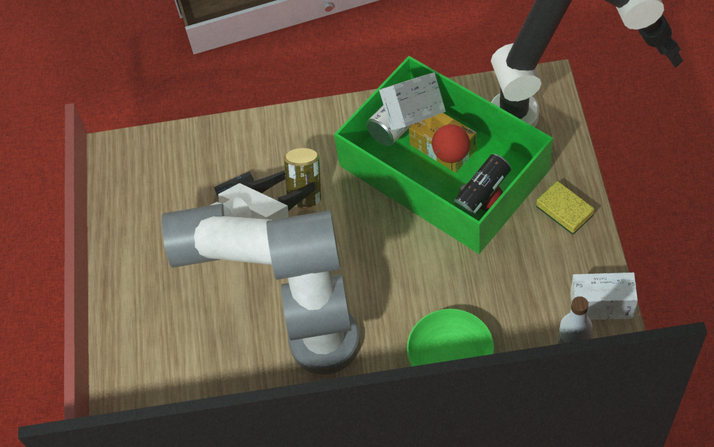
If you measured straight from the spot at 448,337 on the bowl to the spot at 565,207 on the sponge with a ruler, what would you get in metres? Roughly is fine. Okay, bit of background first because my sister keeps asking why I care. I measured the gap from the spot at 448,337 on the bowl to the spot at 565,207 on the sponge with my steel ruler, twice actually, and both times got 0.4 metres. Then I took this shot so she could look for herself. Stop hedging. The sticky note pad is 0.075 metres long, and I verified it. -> 0.4 metres
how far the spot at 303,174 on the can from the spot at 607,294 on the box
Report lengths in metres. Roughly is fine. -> about 0.7 metres
